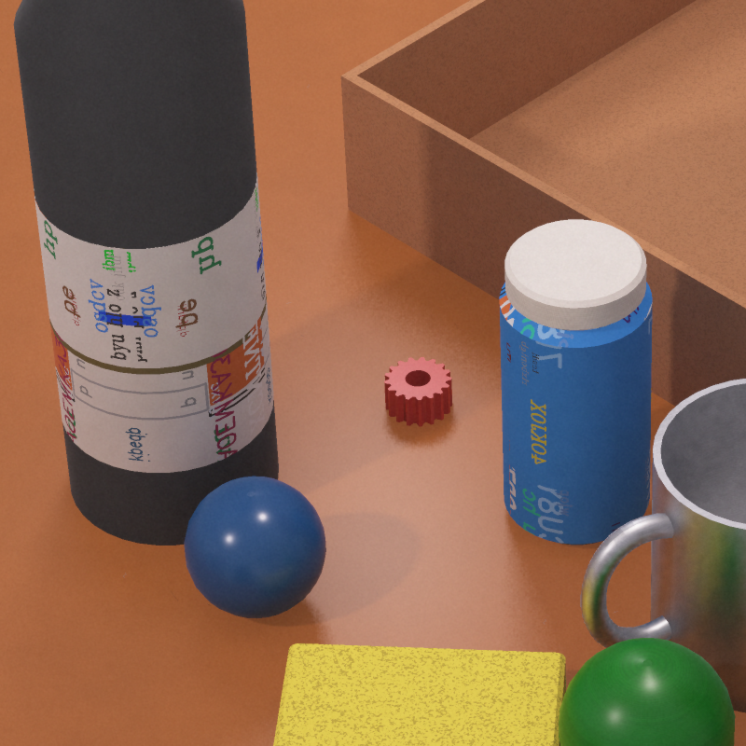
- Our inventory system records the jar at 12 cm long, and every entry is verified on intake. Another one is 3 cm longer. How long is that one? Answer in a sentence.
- That would be 15 cm.
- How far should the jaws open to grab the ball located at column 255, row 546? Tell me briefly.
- 5 cm wide.
